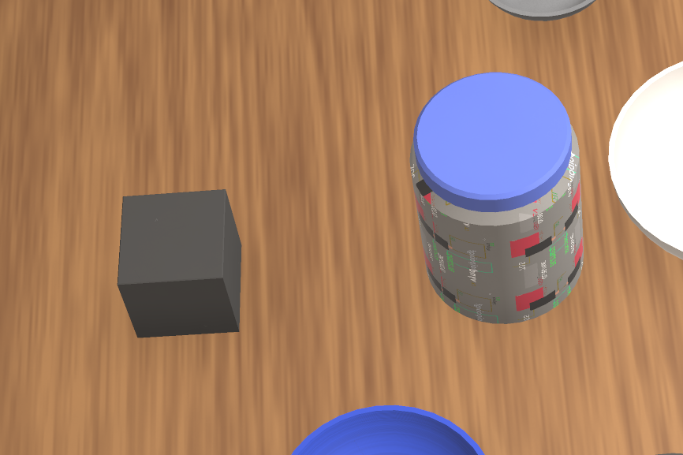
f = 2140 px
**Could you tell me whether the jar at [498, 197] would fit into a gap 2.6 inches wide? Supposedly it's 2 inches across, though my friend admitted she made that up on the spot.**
No.

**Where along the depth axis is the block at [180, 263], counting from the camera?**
Approximately 45.2 inches.

